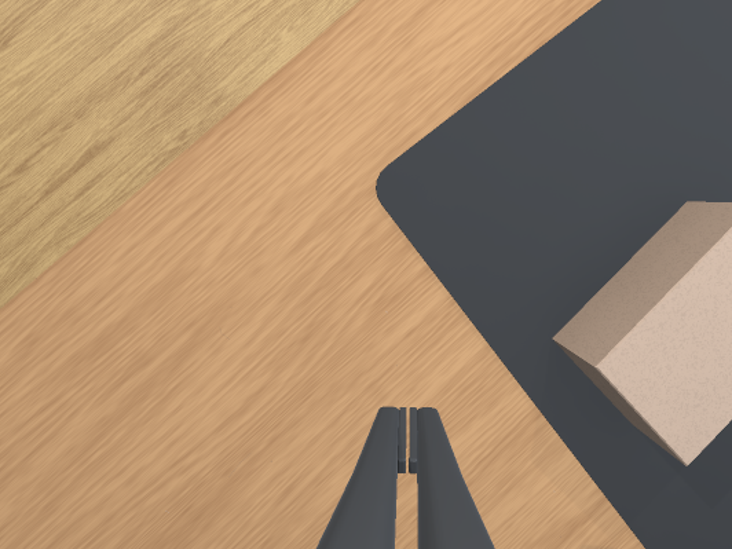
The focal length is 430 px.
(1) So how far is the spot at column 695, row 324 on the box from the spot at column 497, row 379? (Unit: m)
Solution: 0.107 m.
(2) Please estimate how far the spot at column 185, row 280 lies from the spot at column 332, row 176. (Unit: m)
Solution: 0.092 m.
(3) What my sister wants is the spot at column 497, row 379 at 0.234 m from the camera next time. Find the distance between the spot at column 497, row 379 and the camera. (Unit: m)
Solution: 0.252 m.
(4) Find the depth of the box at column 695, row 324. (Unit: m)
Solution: 0.204 m.
